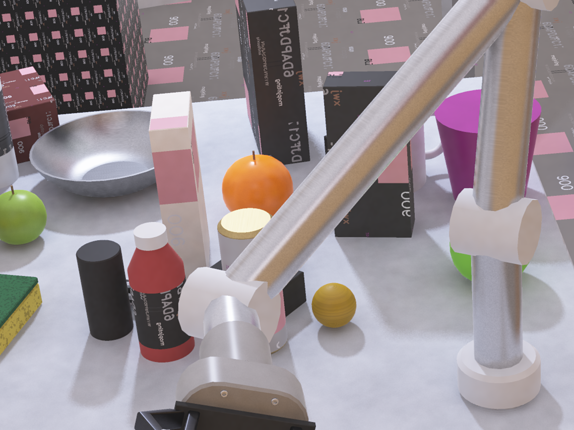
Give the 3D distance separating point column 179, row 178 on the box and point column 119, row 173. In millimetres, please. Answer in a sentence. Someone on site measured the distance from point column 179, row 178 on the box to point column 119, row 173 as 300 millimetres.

Measured in 3D, the distance from point column 179, row 178 on the box to point column 119, row 173 is 300 millimetres.

